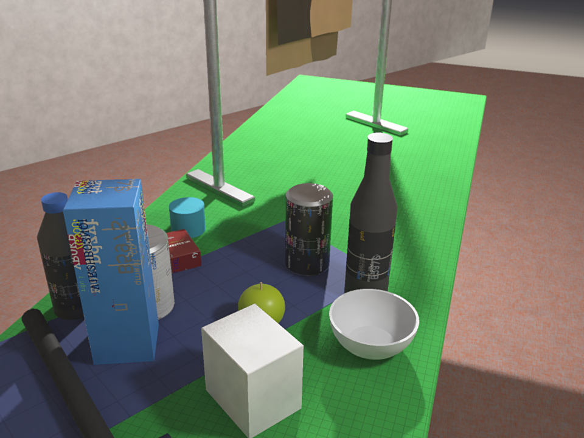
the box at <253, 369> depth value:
578 millimeters
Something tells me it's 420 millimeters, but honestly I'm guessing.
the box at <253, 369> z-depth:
578 millimeters
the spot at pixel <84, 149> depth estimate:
3293 millimeters
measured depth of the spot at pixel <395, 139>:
1333 millimeters
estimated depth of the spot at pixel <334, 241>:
955 millimeters
